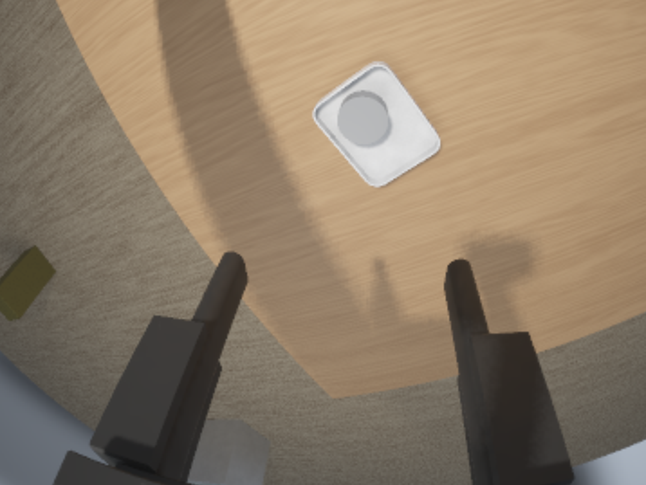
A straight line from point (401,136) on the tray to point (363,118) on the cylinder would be 2.3 in long.
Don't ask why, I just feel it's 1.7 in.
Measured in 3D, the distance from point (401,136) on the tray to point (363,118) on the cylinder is 2.3 in.
